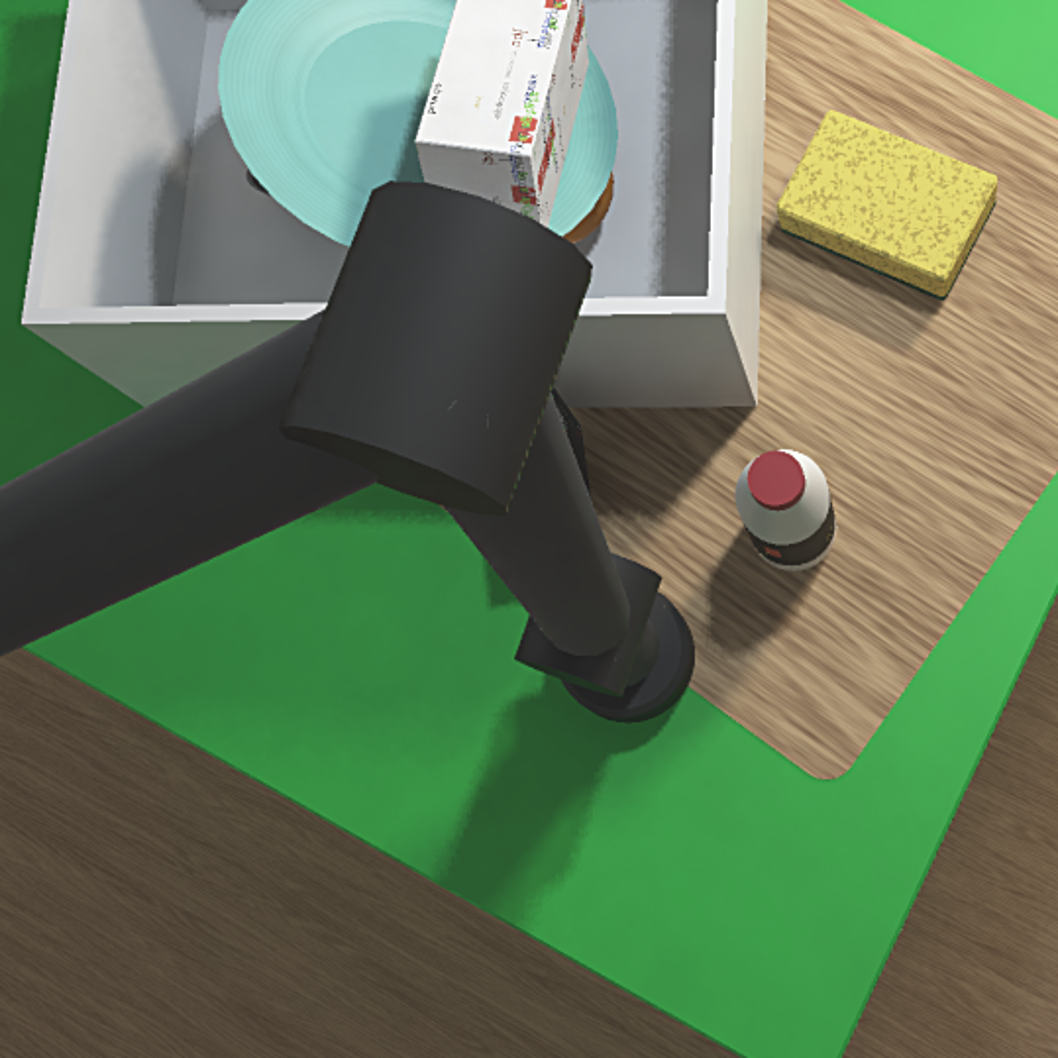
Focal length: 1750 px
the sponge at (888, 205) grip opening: 8 centimeters
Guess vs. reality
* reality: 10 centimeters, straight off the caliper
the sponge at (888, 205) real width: 10 centimeters
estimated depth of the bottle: 117 centimeters
